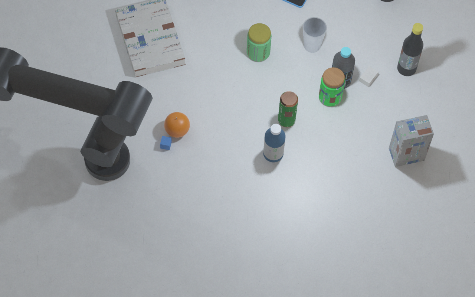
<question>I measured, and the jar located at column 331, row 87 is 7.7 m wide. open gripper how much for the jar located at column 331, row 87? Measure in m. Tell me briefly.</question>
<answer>Roughly 0.07 m. The 7.7 m figure must have the wrong number or unit.</answer>
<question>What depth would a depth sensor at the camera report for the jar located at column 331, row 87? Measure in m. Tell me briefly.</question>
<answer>It's roughly 3.63 m from the lens.</answer>
